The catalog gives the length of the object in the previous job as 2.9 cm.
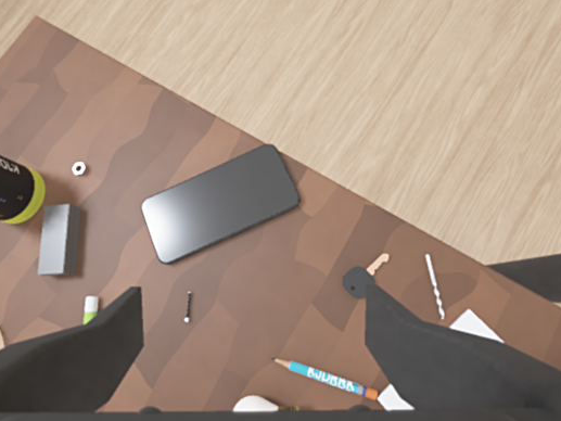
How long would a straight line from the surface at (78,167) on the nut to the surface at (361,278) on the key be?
Roughly 32 cm in a straight line.
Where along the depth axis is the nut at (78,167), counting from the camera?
I'd say 36.5 cm.
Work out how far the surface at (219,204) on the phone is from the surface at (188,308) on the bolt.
That's roughly 10.4 cm.
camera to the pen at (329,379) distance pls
Maybe 29.6 cm.
